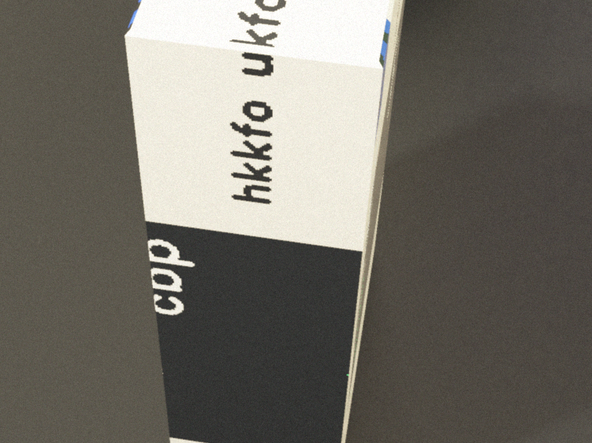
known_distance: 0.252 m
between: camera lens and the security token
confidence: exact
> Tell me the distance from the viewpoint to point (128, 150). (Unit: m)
0.384
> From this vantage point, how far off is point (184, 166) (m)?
0.201
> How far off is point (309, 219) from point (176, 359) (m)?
0.059
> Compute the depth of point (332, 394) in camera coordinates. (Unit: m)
0.248
